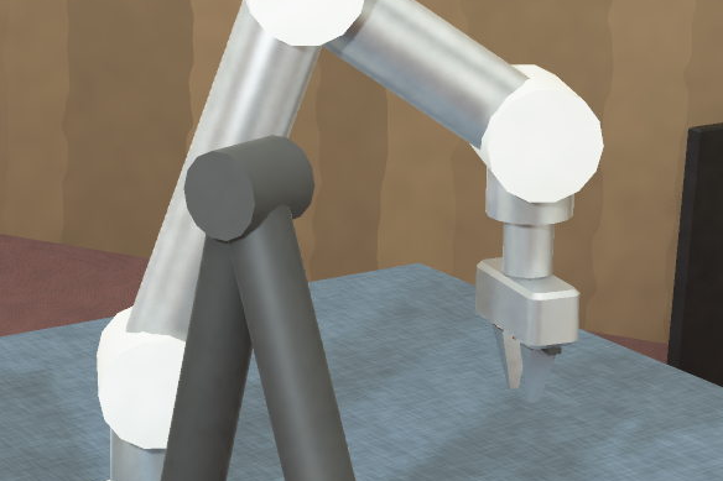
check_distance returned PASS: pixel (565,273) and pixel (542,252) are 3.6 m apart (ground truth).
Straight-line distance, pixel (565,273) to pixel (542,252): 3.6 m.
